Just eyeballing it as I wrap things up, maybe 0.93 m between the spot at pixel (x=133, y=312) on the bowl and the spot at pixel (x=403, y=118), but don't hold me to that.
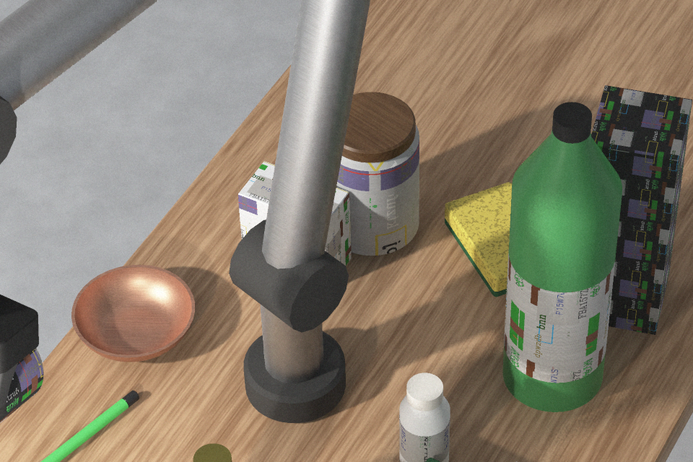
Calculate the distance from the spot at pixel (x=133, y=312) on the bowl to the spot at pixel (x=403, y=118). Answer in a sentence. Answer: The distance from the spot at pixel (x=133, y=312) on the bowl to the spot at pixel (x=403, y=118) is 0.3 m.
